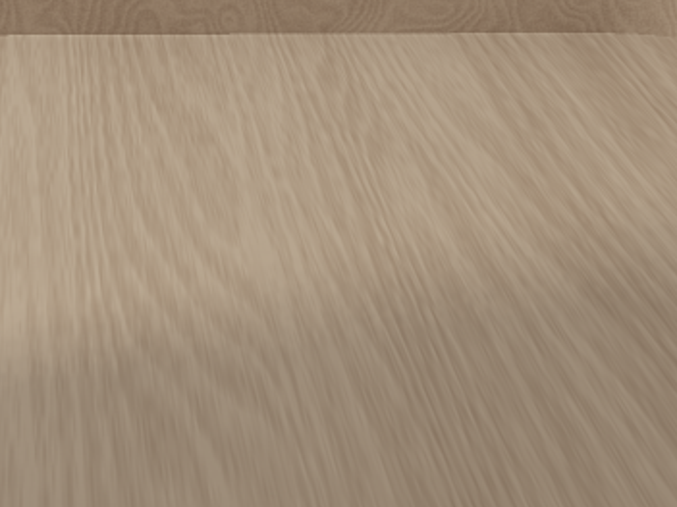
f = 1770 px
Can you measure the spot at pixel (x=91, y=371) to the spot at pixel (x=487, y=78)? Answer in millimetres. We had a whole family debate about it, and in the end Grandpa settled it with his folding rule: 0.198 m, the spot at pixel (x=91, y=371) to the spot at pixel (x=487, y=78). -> 198 mm.
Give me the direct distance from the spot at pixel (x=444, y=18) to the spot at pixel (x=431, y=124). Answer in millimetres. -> Roughly 81 mm.
